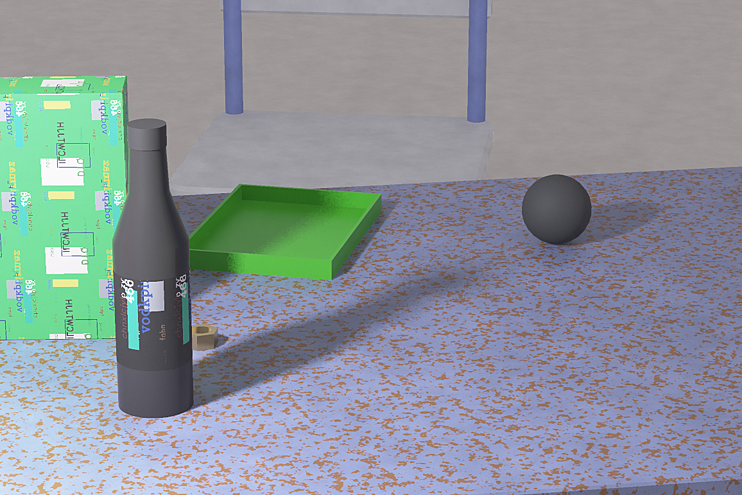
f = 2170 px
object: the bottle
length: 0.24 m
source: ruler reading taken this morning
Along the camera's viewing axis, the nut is 1.87 m out.
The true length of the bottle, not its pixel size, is 0.24 m.
